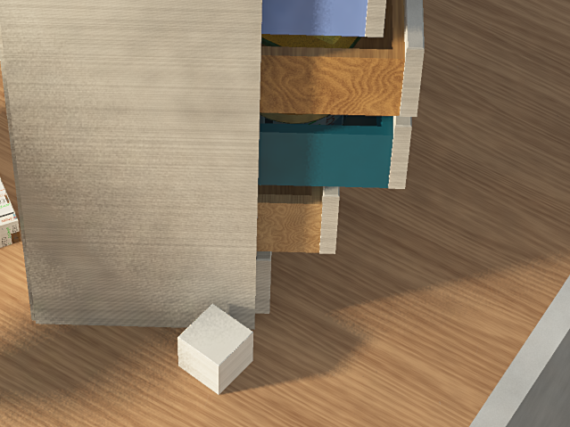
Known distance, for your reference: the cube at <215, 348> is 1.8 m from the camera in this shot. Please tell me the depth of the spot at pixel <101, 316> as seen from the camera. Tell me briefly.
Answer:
1.9 m.
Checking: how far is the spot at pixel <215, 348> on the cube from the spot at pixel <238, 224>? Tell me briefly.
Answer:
0.1 m
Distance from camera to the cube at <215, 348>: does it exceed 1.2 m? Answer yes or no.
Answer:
Yes.
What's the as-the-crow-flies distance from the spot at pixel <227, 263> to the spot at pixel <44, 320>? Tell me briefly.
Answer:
I get 0.2 m.
